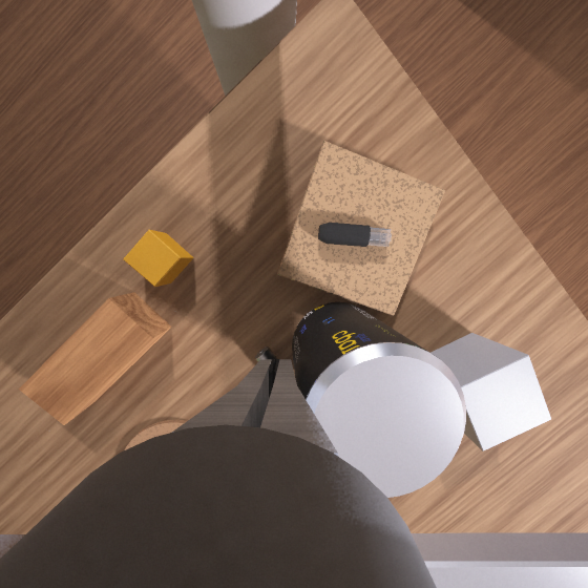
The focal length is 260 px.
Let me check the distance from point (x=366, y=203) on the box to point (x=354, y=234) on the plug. approx 28 mm
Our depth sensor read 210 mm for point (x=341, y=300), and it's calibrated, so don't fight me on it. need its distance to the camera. That's given as 210 mm.
